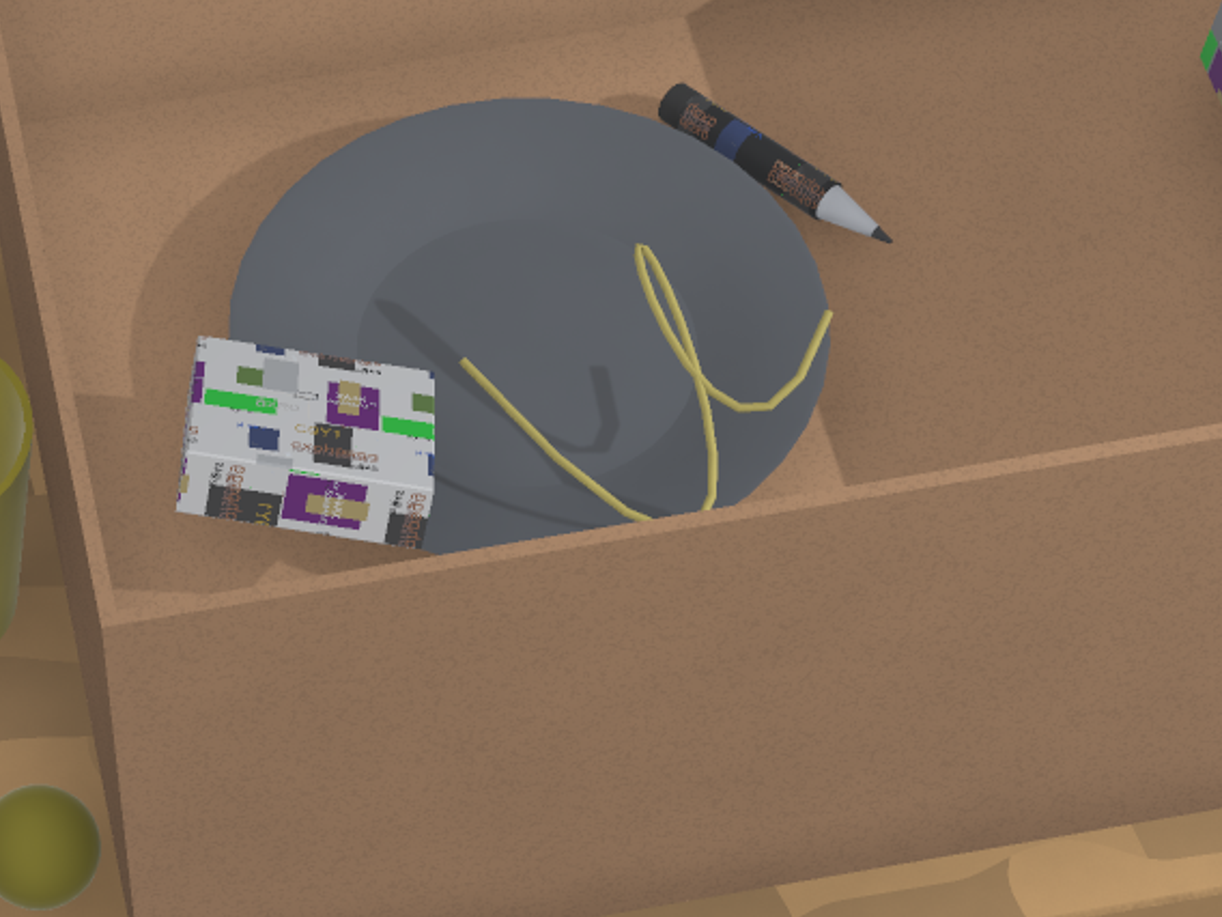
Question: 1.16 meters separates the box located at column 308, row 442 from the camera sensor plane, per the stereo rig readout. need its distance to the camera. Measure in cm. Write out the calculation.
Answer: Depth ≈ 116.0 cm, as given
So the depth is 116.0 cm.
